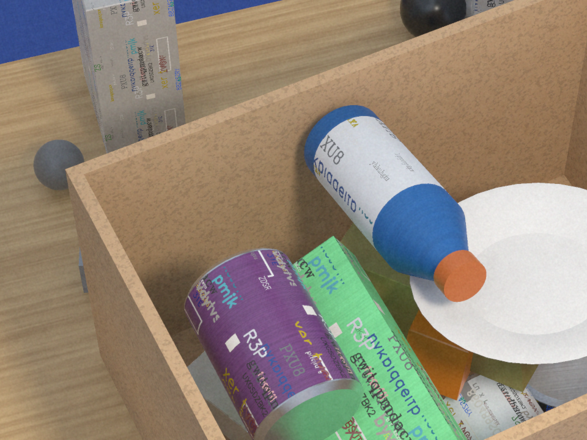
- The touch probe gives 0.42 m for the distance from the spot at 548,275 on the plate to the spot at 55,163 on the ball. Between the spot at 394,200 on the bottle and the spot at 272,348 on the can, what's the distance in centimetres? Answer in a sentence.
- In the real scene, the spot at 394,200 on the bottle and the spot at 272,348 on the can are separated by 12.8 centimetres, point to point.
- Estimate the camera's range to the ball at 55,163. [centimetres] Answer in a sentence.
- The z-distance from the camera to the ball at 55,163 is 137 centimetres.
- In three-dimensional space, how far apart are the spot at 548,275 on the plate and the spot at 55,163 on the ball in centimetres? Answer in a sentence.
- A straight line from the spot at 548,275 on the plate to the spot at 55,163 on the ball would be 42 centimetres long.
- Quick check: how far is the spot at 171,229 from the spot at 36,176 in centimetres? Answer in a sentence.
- The vector from the spot at 171,229 to the spot at 36,176 has a length of 20.7 centimetres.
